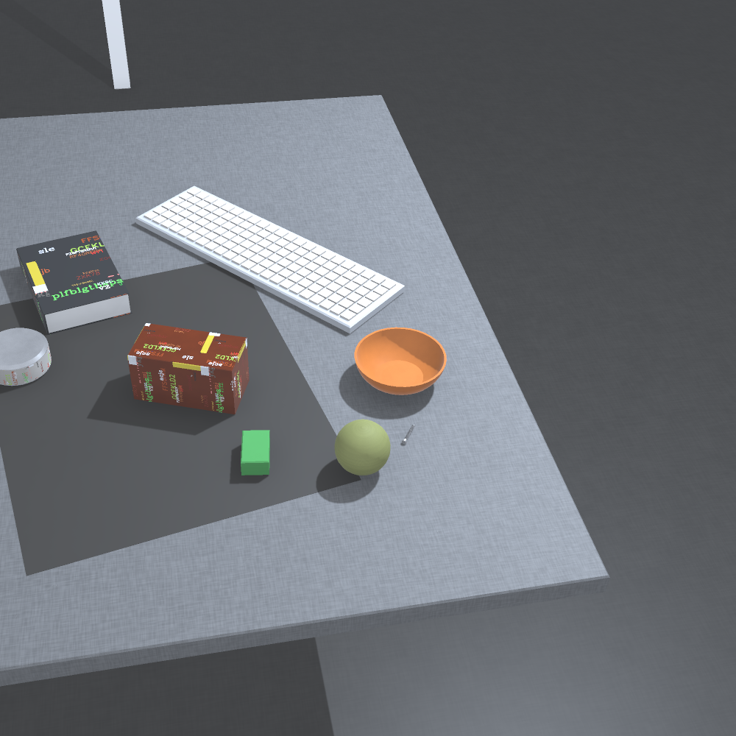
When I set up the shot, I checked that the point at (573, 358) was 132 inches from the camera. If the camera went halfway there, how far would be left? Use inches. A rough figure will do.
66 inches.
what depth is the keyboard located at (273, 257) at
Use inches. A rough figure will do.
About 81 inches.
